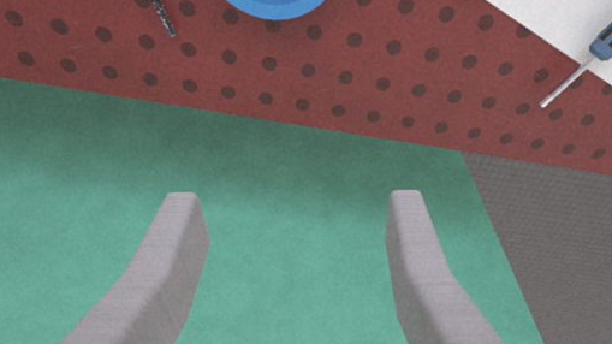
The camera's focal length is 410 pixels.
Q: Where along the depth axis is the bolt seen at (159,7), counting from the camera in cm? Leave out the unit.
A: 29.5
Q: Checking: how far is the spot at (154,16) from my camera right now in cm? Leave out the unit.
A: 30.6
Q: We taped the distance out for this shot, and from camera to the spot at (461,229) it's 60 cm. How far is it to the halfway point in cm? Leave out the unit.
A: 30
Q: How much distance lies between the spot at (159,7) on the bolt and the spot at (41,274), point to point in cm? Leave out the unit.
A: 32.4
